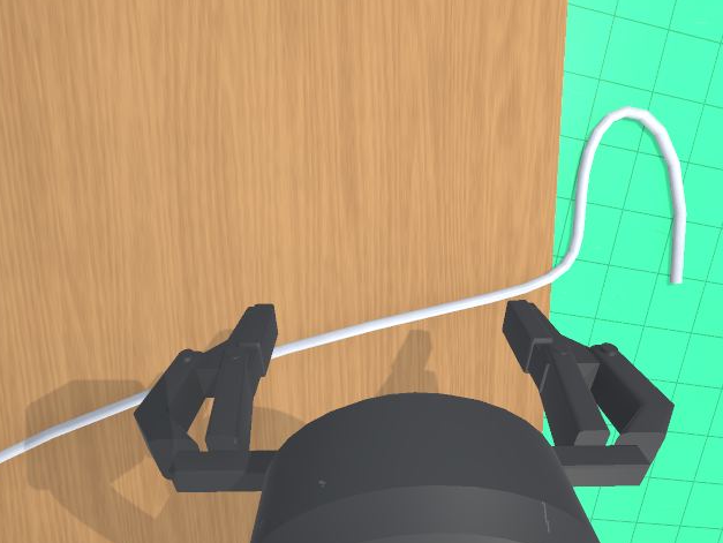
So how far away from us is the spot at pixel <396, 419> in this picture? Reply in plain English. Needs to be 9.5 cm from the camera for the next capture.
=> Approximately 6.8 cm.
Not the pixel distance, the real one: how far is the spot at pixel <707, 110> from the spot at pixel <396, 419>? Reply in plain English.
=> About 26.2 cm apart.
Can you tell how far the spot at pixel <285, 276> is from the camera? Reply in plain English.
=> Looks like 20.2 cm.
